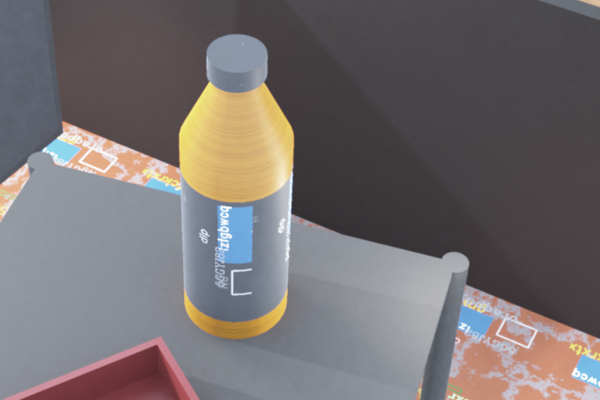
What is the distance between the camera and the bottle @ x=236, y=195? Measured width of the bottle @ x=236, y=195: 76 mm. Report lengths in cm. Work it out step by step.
True size ≈ 7.6 cm (given)
Edge pixels: (181, 186), (291, 186)
Size in pixels = 291 - 181 = 110 px
Focal length ≈ 1360 px
Depth = focal length × true size / size in pixels = 1360 × 7.6 / 110 = 94.0 cm
